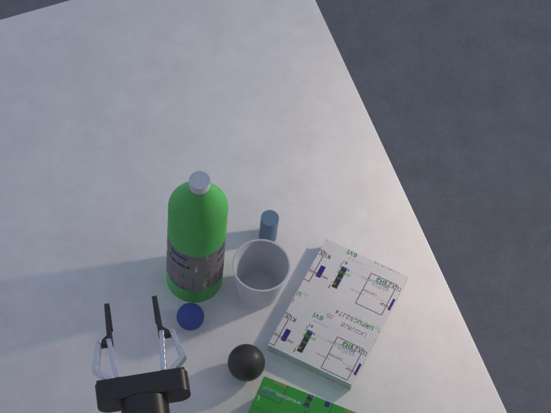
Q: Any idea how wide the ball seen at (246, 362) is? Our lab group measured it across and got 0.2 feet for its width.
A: 0.2 feet
